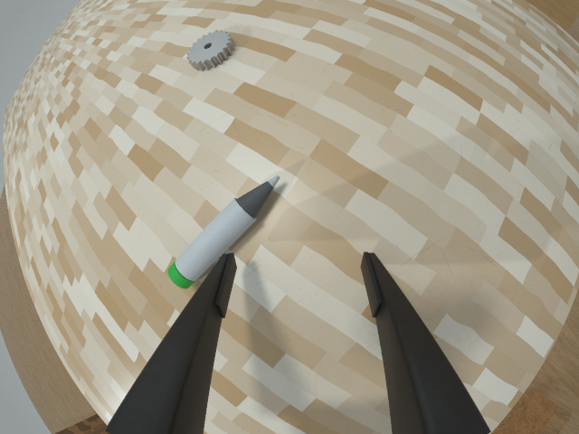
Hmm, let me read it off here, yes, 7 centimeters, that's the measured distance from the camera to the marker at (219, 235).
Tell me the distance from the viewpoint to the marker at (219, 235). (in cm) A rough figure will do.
Depth: 7 centimeters.
